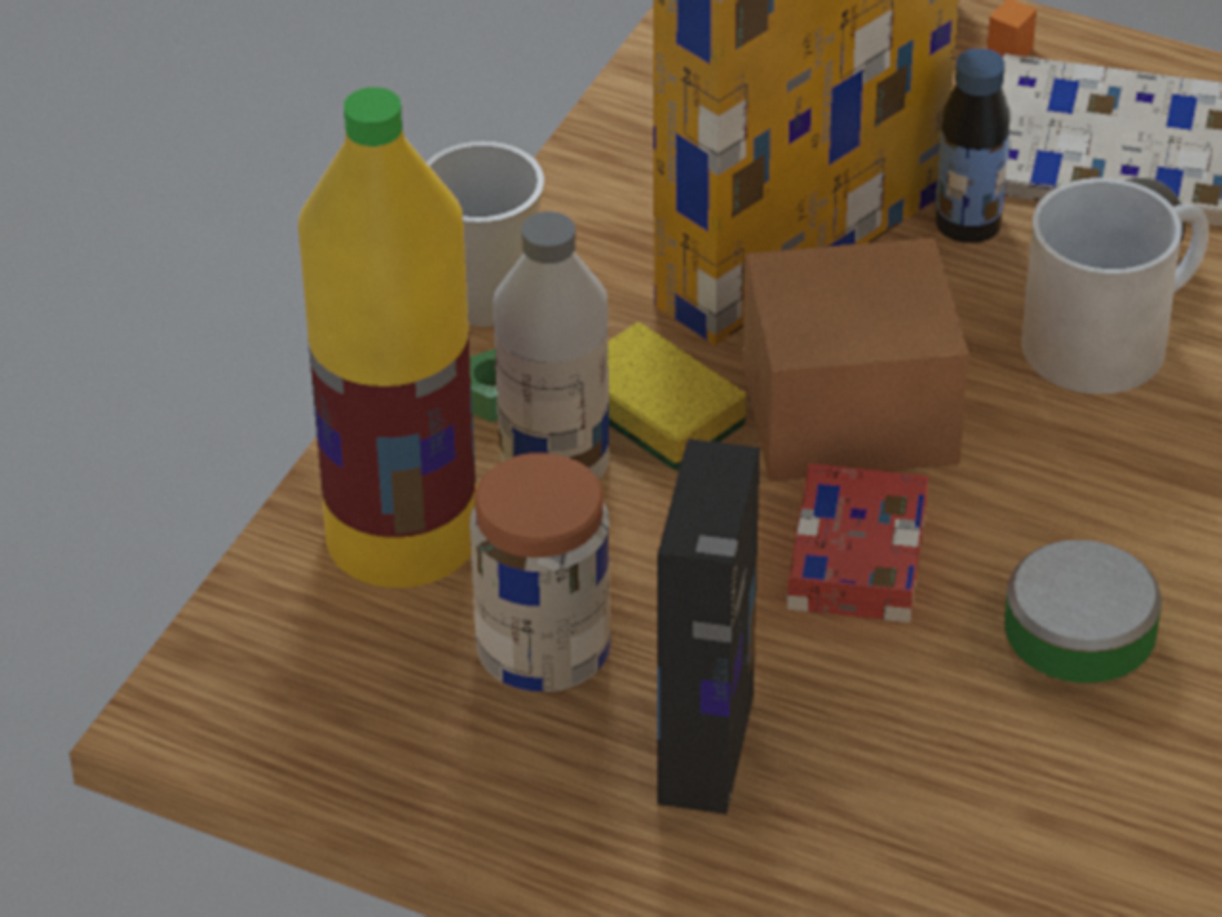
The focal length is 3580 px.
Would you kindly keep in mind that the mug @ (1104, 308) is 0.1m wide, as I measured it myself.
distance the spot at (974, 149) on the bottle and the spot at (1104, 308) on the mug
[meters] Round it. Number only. 0.2
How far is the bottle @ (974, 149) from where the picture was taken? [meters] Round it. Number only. 2.5
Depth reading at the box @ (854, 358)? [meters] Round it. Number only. 2.3
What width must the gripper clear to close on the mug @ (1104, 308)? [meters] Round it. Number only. 0.1
